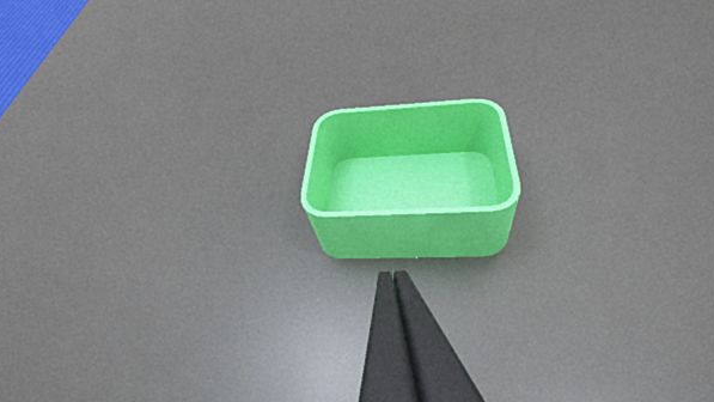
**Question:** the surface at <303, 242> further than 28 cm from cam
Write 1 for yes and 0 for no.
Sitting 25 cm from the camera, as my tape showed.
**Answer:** 0

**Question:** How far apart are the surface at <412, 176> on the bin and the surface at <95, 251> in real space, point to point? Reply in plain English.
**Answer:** Straight-line distance, the surface at <412, 176> on the bin to the surface at <95, 251>: 22 cm.

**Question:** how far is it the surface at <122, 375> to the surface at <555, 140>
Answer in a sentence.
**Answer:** The straight-line distance between the surface at <122, 375> and the surface at <555, 140> is 29 cm.

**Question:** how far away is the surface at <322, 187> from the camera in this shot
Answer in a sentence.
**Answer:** The distance between the lens and the surface at <322, 187> is 25 cm.

